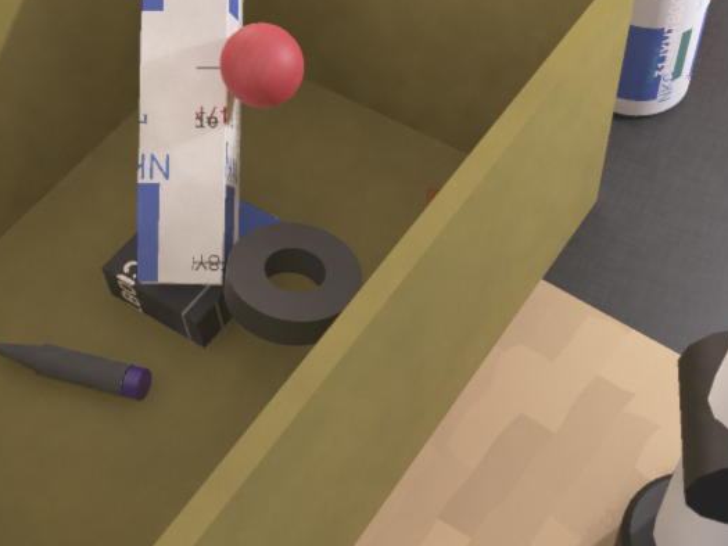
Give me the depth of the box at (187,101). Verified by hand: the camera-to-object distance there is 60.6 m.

I think there's been a mix-up: it looks like 60.6 centimeters, not 60.6 m.

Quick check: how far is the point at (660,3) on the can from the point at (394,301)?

30 centimeters

